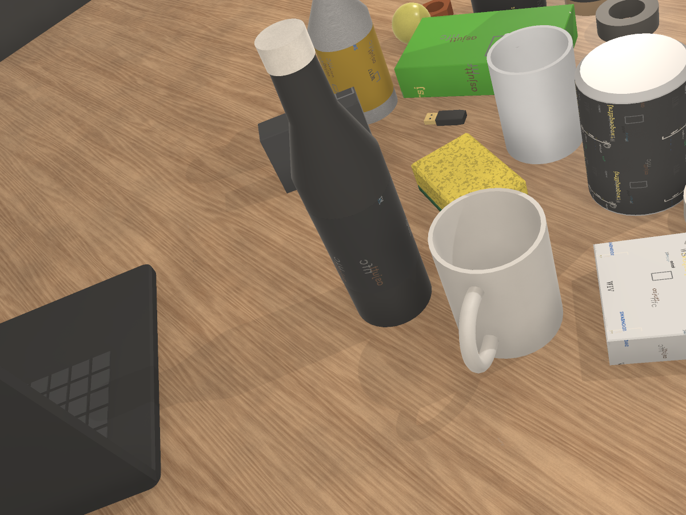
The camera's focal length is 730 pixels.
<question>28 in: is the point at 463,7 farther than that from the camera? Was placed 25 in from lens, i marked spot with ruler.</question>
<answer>no</answer>
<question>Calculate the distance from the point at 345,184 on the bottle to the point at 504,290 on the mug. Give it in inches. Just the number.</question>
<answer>4</answer>
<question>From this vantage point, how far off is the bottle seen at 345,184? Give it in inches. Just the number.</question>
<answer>14</answer>
